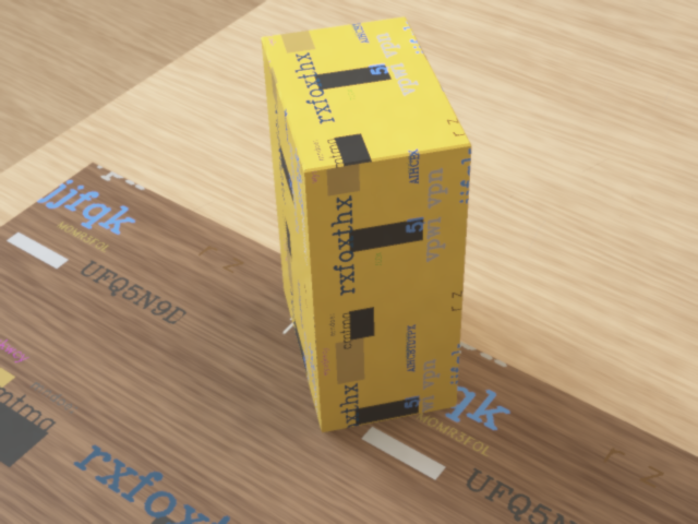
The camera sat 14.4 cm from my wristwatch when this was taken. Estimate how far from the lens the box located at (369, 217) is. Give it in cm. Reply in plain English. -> The box located at (369, 217) has a depth from the camera of 42 cm.
